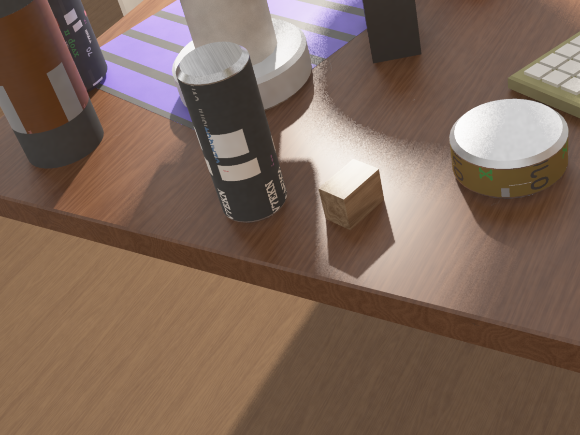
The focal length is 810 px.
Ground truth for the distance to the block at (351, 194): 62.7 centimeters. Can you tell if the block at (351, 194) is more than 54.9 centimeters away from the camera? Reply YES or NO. YES
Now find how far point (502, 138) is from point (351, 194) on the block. Approximately 12.5 centimeters
